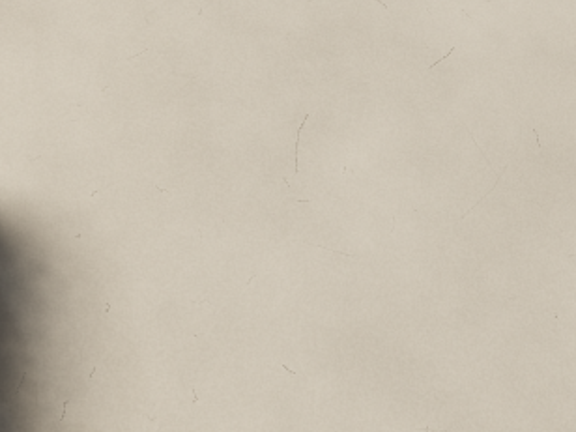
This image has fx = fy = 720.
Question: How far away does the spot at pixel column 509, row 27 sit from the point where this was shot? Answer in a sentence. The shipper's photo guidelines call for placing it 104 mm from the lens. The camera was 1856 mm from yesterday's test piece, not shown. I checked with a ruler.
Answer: The scene depth at the spot at pixel column 509, row 27 is 257 mm.

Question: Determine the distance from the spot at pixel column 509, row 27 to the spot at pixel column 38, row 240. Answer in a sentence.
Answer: The vector from the spot at pixel column 509, row 27 to the spot at pixel column 38, row 240 has a length of 165 mm.

